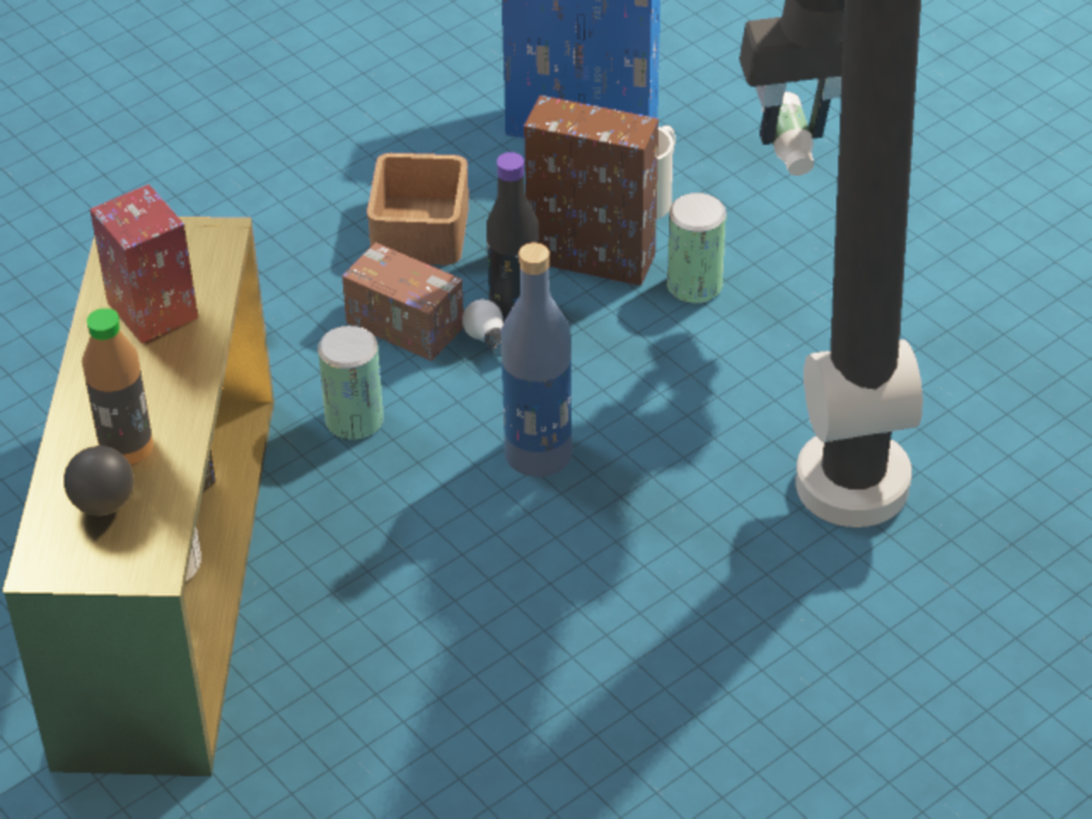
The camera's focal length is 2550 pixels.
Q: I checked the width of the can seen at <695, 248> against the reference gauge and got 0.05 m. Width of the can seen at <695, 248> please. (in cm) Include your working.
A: Actual size = 5.0 cm (given)
Answer: 5.0 cm
